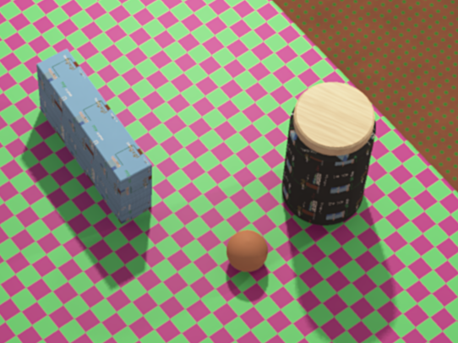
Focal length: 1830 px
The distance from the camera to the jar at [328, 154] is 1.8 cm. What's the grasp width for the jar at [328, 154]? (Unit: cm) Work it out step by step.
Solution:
1.8 cm can't be right, so I'll go by the picture.
Distance ~ 182.8 cm
Endpoints: (286, 146), (369, 161)
Size in pixels = sqrt((369 - 286)**2 + (161 - 146)**2) = 84 px
Physical size = distance * size in pixels / focal length = 182.8 * 84 / 1830 = 8.4 cm
